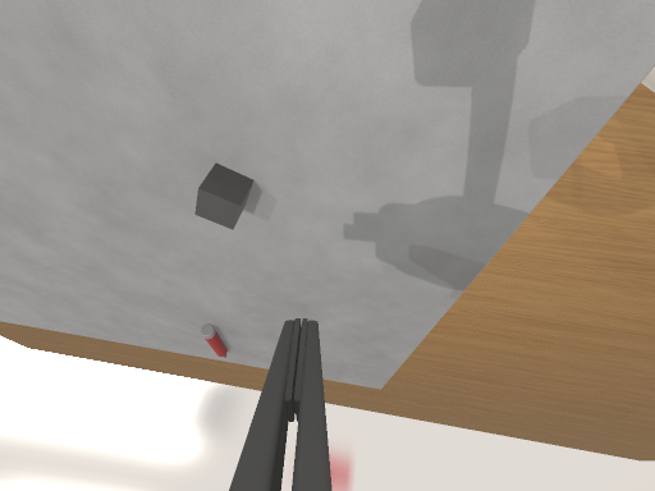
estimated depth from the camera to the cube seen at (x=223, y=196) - 6.3 inches
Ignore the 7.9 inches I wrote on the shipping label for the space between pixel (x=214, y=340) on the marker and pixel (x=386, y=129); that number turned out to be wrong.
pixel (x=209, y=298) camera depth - 12.8 inches
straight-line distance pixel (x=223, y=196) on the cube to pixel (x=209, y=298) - 7.9 inches
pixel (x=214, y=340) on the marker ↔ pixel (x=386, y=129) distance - 14.5 inches
